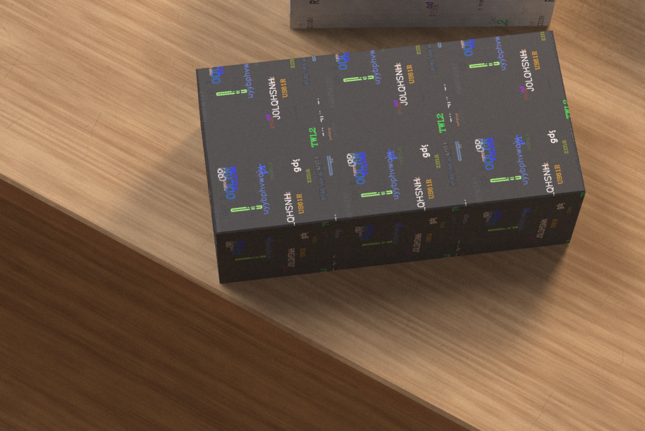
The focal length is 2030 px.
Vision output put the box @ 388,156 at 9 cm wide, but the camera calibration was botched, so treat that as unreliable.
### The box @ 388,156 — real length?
18.3 cm.

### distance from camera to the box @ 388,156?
100 cm.

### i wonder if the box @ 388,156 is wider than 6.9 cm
Yes.

